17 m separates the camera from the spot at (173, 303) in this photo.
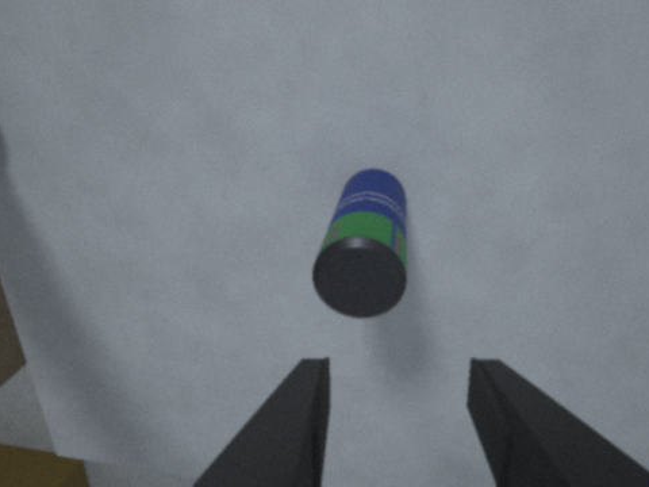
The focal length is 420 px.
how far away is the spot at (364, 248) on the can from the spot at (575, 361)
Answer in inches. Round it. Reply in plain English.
roughly 12 inches
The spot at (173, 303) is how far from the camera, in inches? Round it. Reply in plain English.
Roughly 17 inches. The 17 m figure must have the wrong number or unit.
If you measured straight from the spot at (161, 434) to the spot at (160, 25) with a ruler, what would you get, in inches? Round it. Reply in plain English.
About 18 inches apart.
